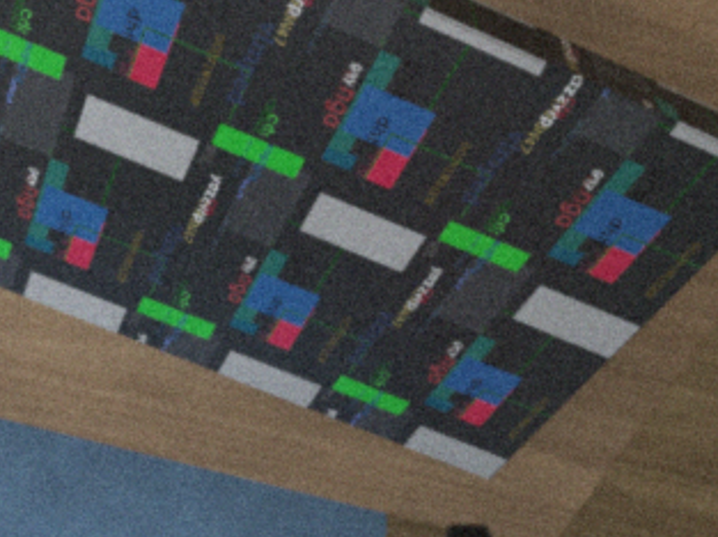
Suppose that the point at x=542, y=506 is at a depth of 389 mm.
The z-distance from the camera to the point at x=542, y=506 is 389 mm.
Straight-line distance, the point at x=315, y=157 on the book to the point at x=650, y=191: 96 mm.
